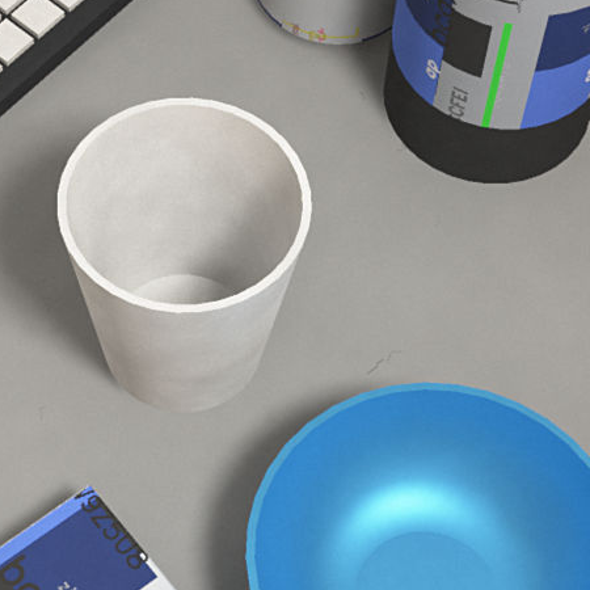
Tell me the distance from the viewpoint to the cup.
About 80.7 cm.
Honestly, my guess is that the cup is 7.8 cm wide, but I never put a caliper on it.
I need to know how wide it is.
About 8.5 cm.
